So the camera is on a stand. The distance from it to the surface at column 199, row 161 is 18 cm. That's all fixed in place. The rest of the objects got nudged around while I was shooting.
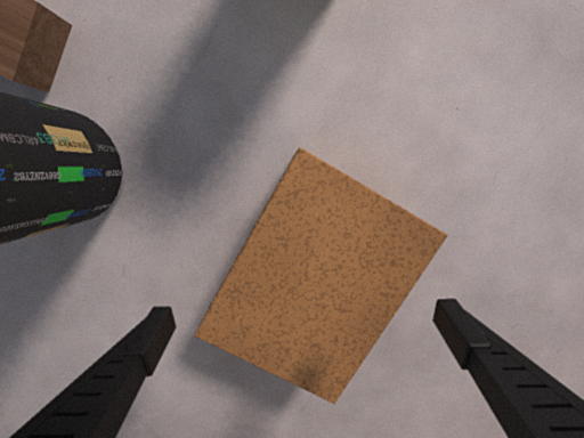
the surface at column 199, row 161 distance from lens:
18 cm
